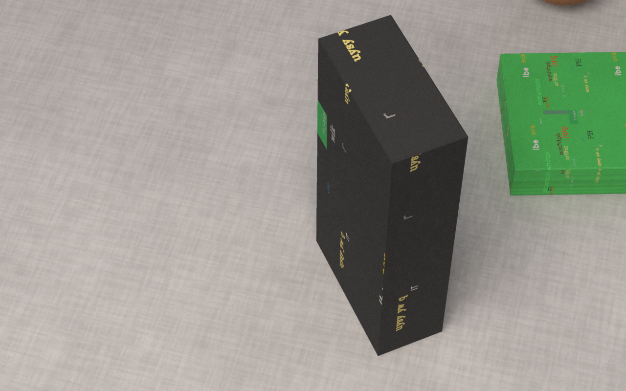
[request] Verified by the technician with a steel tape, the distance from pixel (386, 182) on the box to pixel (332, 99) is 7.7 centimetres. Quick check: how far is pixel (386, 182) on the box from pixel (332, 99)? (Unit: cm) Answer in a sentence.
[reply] The stated value is 7.7 centimetres.
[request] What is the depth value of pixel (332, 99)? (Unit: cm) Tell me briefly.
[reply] Depth: 96.2 centimetres.
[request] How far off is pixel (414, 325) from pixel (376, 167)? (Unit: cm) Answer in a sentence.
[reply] It comes to 16.9 centimetres.
